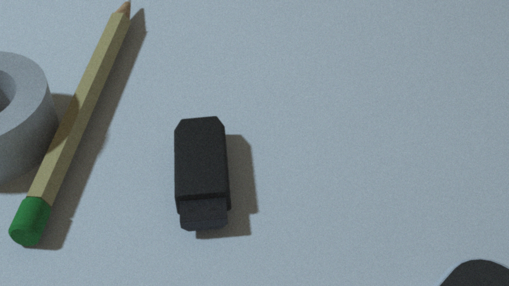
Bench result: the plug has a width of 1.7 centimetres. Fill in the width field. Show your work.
Real size ≈ 1.7 cm (your figure)
Answer: 1.7 cm
